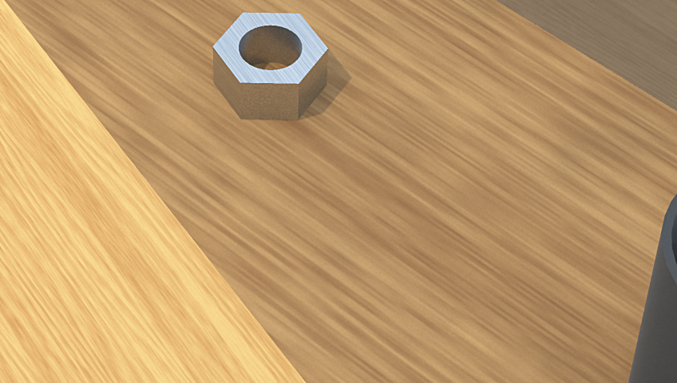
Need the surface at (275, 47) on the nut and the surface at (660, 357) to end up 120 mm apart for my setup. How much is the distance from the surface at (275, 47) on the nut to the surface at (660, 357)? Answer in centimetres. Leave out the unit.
23.8
